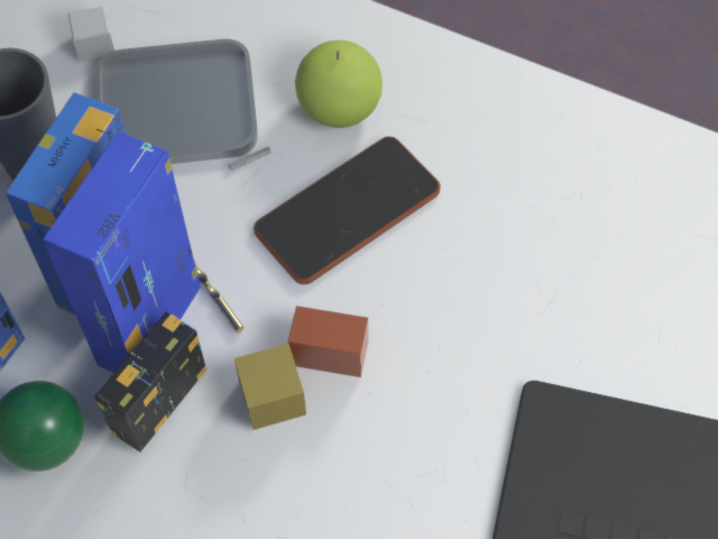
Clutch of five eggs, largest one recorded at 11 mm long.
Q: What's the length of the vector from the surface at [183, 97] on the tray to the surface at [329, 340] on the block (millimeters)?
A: approximately 293 millimeters
